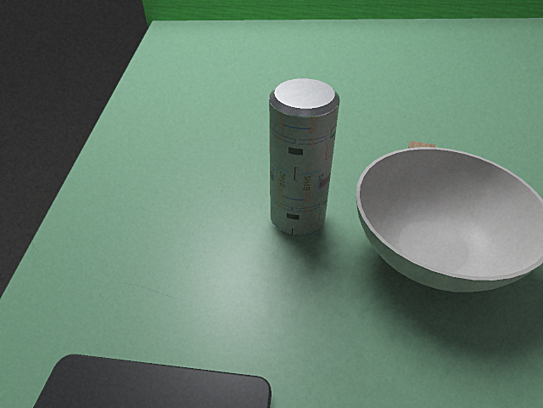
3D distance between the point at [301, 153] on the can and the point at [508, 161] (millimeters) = 287
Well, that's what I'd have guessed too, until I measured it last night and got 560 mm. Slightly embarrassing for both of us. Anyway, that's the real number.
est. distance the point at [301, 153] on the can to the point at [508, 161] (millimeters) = 560
